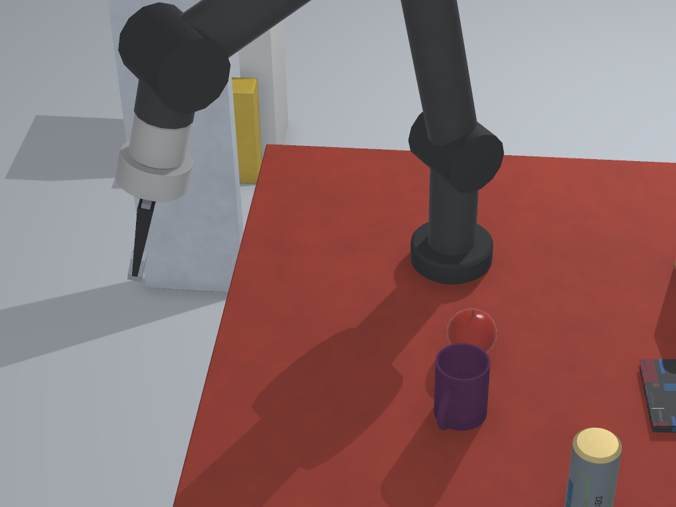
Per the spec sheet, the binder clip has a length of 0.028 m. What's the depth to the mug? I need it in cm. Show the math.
True span ≈ 10.6 cm
Edge pixels: (460, 430), (463, 343)
Apparent span = sqrt((463 - 460)^2 + (430 - 343)^2) = 87 px
Focal length ≈ 1420 px
Depth = focal length * true span / apparent span = 1420 * 10.6 / 87 = 173.0 cm
